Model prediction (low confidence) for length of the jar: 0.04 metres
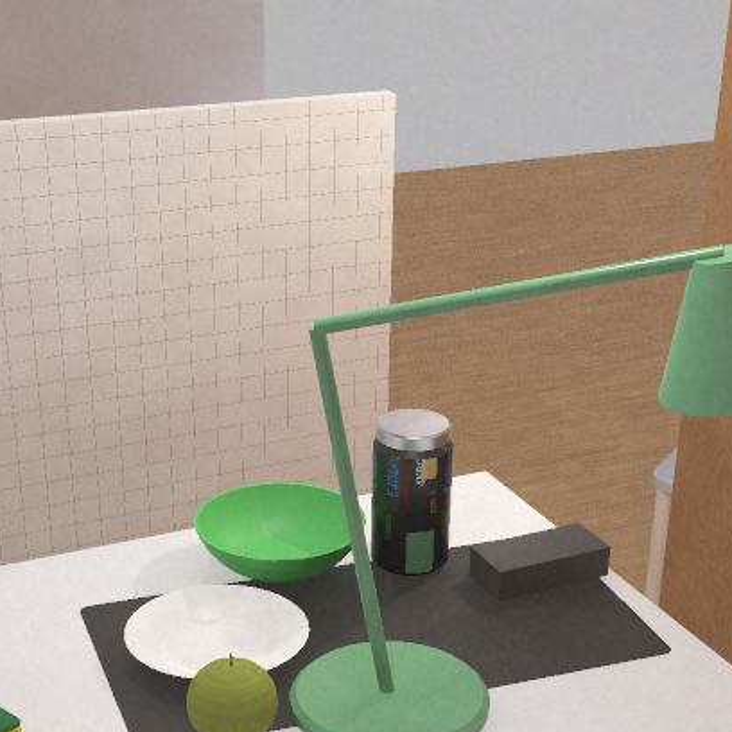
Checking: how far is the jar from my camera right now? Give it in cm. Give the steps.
True size ≈ 15.0 cm
Edge pixels: (407, 575), (415, 410)
Size in the image = √((415 − 407)² + (575 − 410)²) = 165 px
Focal length ≈ 1560 px
Depth = focal length × true size / size in the image = 1560 × 15.0 / 165 = 141.8 cm
